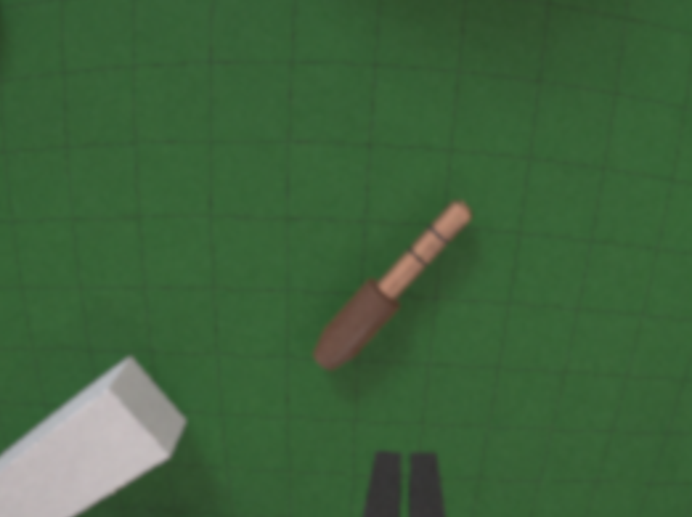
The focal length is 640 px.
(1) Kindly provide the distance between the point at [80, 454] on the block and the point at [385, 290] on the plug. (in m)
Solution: 0.097 metres
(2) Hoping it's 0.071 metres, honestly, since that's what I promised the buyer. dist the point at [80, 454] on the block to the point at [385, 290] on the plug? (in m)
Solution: 0.097 metres
